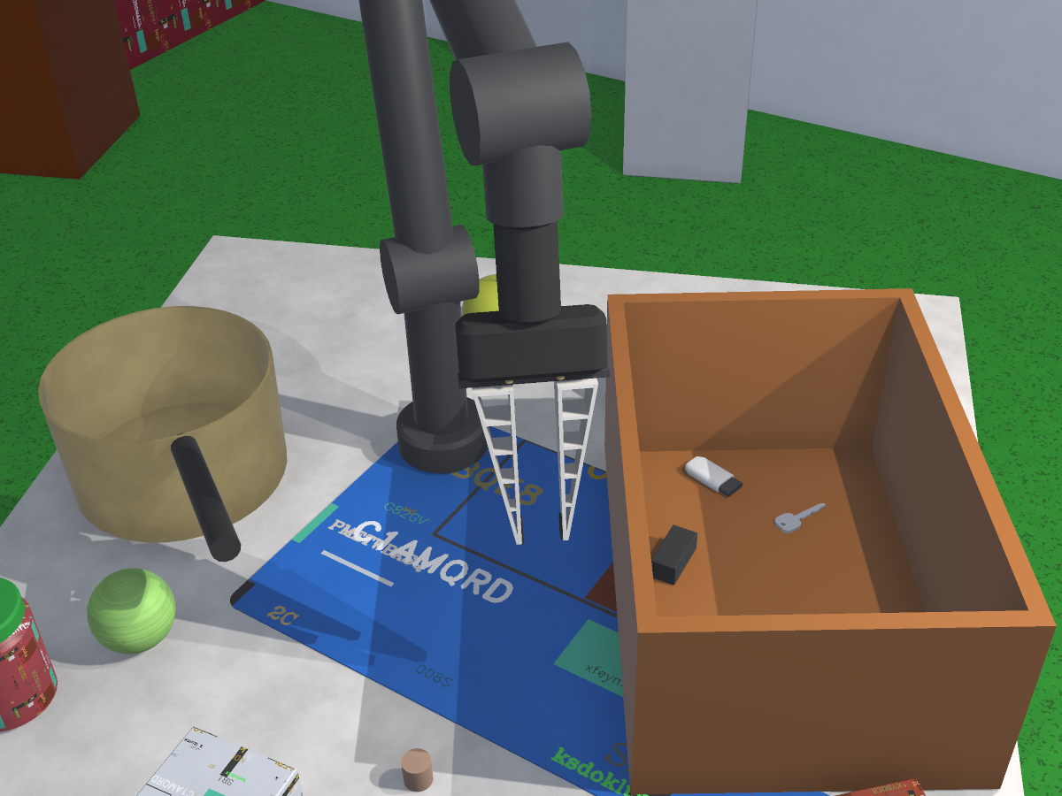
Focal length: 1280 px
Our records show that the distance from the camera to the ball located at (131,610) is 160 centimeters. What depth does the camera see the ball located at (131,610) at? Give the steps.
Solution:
Distance ≈ 160.0 cm, as given
No estimate is needed, so the answer is 160.0 cm.
